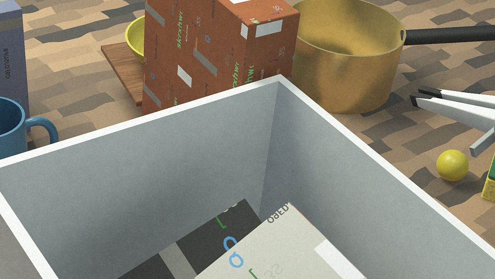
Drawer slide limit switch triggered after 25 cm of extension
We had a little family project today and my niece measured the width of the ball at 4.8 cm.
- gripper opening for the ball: 4.8 cm.
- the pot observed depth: 152.2 cm.
